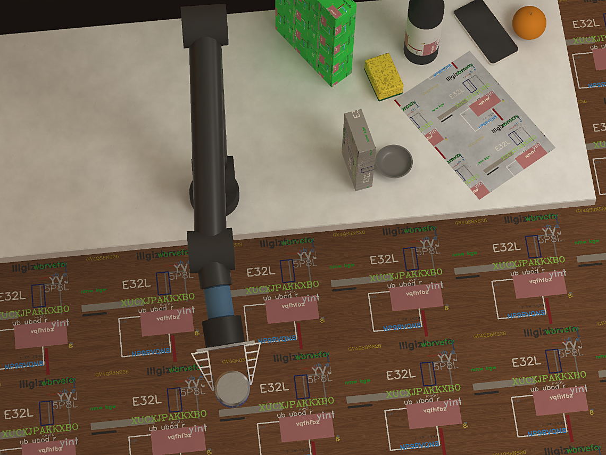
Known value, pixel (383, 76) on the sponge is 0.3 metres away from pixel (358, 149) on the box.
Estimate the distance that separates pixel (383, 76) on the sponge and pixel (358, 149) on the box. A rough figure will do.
0.3 metres.
